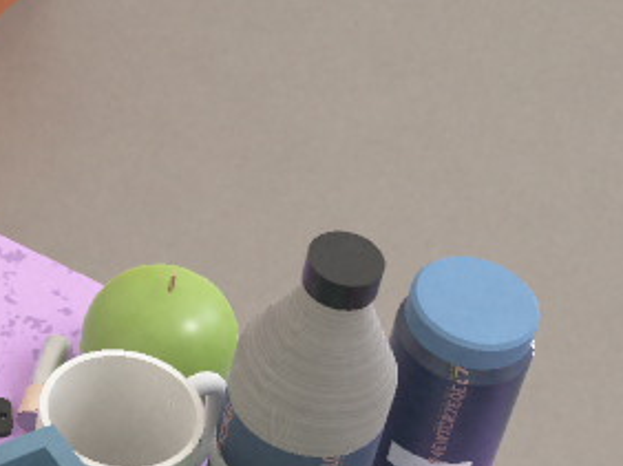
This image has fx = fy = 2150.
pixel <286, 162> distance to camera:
2.25 meters
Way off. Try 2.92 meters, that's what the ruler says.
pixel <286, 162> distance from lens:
2.92 meters
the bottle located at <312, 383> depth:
1.07 meters
